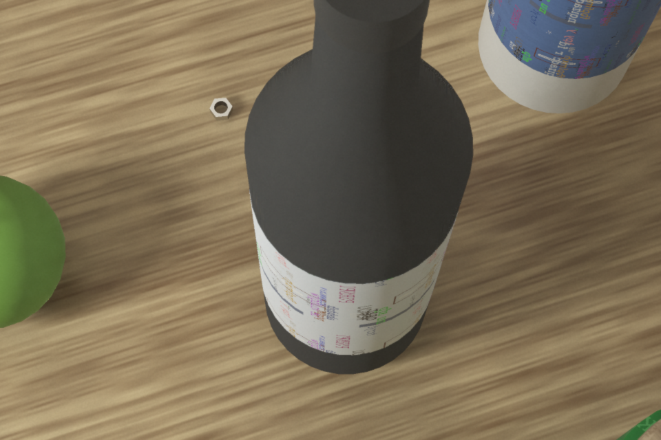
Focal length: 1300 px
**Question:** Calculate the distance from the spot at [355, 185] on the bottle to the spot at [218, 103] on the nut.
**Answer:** The distance is about 252 mm.

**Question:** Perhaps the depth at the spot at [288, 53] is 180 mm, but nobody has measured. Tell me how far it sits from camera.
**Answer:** Maybe 645 mm.

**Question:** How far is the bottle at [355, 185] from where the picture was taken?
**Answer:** Somewhere near 394 mm.

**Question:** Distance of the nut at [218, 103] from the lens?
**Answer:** Roughly 633 mm from the viewpoint.

